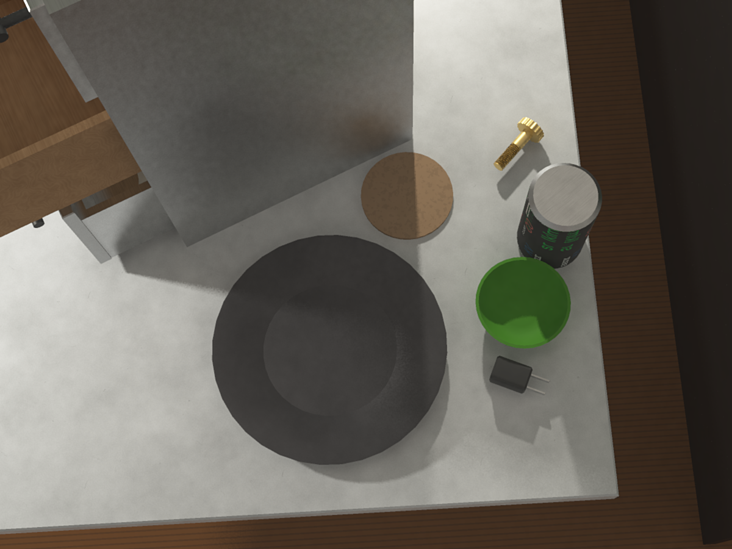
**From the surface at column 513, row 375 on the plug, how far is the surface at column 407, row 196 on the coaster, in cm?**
21.4 cm

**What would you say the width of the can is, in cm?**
6.4 cm

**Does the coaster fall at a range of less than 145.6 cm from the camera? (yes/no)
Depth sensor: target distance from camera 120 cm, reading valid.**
yes

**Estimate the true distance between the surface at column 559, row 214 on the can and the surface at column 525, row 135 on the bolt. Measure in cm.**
16.5 cm

